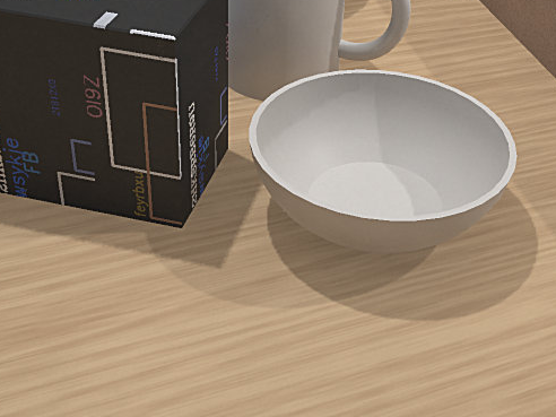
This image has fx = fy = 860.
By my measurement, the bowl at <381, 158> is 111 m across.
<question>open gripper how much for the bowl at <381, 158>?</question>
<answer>It looks closer to 111 millimetres, so I'd double-check that 111 m.</answer>
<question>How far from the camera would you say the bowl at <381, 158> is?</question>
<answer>around 425 millimetres</answer>
